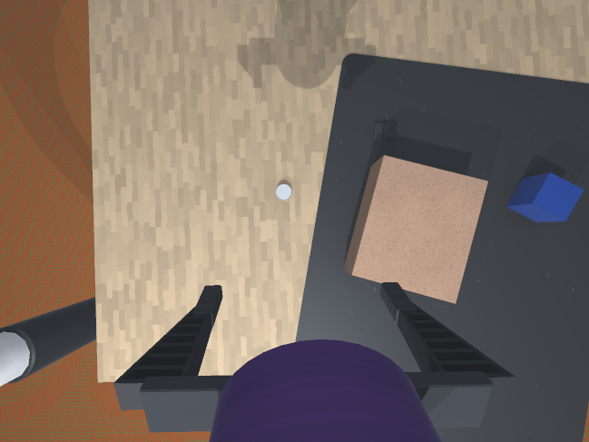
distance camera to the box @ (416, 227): 387 millimeters
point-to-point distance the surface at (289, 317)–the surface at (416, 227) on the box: 232 millimeters
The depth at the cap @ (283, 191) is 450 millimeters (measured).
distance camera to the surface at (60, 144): 1311 millimeters
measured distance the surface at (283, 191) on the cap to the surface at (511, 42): 417 millimeters
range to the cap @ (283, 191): 450 millimeters
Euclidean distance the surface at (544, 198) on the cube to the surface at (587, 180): 115 millimeters
